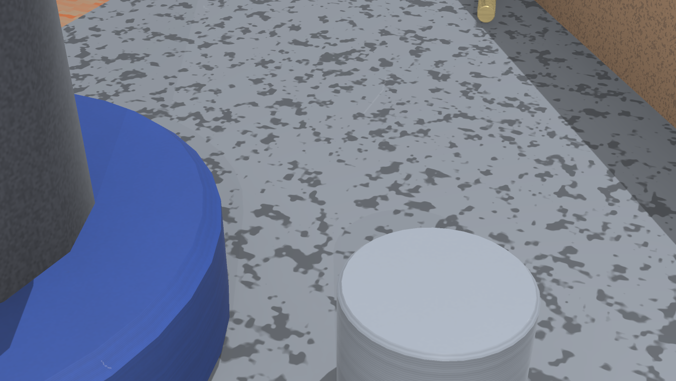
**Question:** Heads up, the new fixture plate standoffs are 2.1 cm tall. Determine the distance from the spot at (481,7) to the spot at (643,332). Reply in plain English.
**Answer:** 19.7 cm

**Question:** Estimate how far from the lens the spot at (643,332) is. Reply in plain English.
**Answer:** 20.9 cm.

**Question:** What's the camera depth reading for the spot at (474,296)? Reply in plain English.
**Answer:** Depth: 16.6 cm.

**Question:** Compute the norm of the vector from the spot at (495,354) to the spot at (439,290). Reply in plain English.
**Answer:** Roughly 1.9 cm in a straight line.

